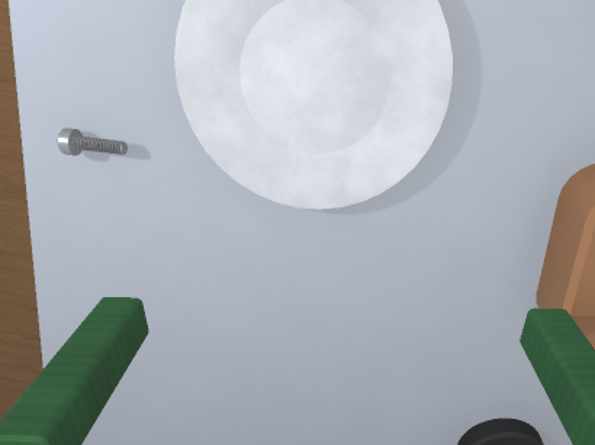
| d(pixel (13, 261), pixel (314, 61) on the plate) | 113.2 centimetres |
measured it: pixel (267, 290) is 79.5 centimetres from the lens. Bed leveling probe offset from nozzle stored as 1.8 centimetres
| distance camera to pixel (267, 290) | 79.5 centimetres |
